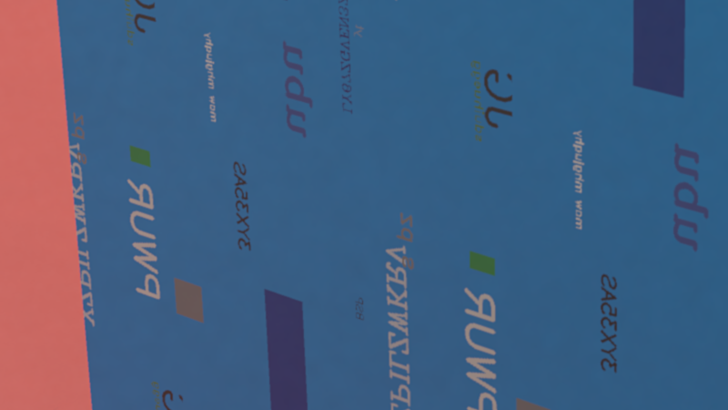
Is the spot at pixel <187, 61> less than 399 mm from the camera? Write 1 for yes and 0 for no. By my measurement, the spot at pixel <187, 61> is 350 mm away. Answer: 1
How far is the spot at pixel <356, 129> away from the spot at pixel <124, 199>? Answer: 51 mm
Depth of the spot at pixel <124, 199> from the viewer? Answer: That's 369 mm.
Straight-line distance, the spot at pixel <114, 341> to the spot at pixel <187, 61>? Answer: Straight line: 52 mm.
